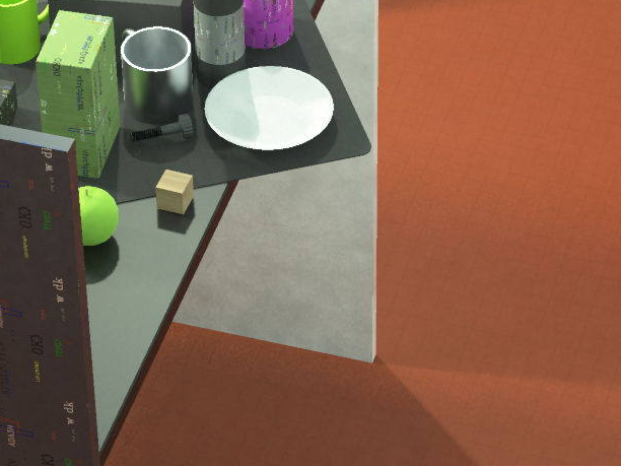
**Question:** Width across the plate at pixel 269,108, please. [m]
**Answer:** I'd say 0.15m.

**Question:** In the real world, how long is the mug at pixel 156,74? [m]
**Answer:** I'd put the mug at pixel 156,74 at 0.12m.

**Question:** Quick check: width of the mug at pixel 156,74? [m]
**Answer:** Roughly 0.08m.

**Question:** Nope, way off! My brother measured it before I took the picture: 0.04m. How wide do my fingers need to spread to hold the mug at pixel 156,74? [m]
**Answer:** The stated value is 0.04m.

